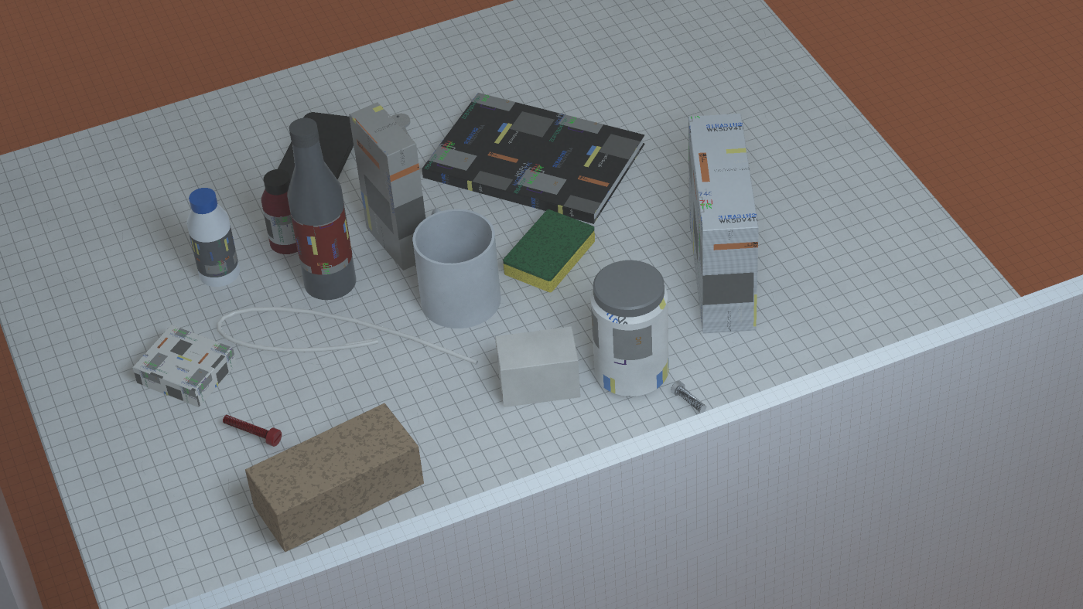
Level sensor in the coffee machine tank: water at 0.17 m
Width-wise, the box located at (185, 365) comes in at 0.09 m.
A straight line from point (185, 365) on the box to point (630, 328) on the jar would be 0.49 m long.
